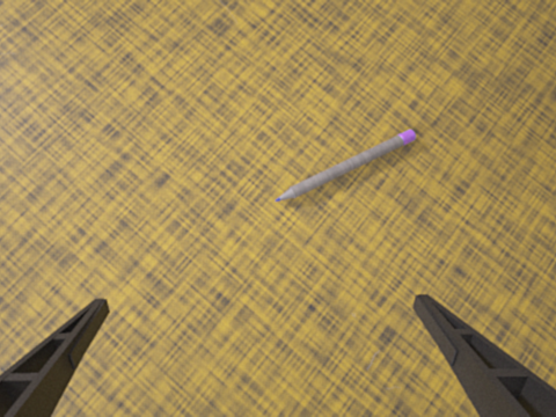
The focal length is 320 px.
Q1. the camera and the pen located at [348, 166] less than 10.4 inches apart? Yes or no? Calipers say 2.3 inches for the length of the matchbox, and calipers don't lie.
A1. yes

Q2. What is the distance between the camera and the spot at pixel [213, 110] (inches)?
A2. 7.7 inches

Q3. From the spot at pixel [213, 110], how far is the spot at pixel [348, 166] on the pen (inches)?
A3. 3.5 inches

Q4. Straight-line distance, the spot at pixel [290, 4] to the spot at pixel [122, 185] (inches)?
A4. 6.3 inches

